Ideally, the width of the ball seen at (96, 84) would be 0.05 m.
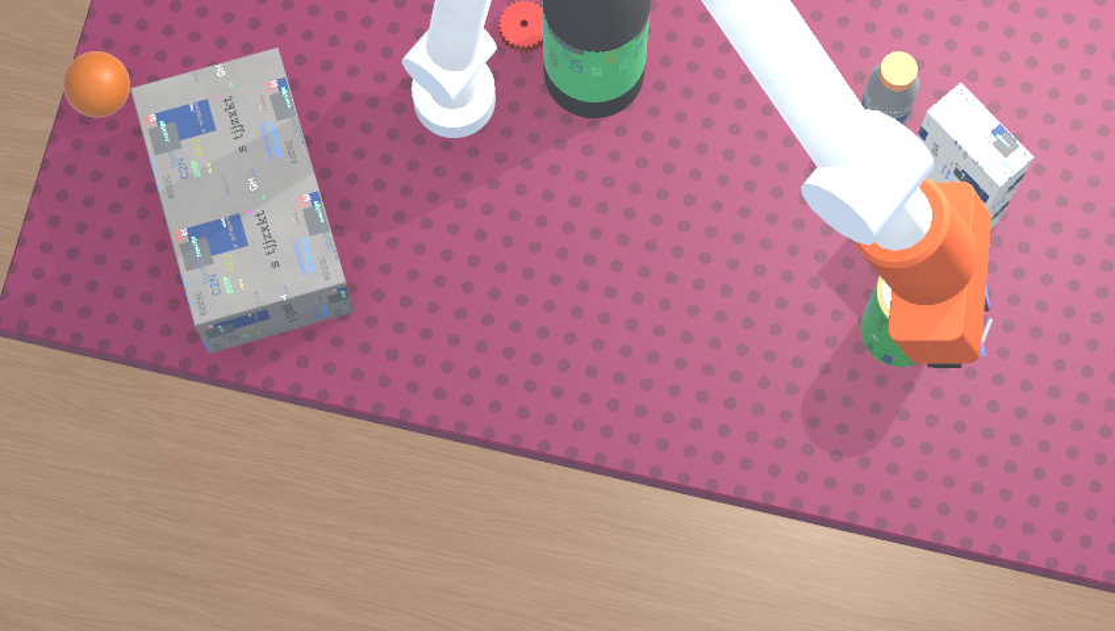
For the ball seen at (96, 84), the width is 0.06 m.
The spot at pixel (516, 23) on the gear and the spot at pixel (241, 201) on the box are 0.3 m apart.
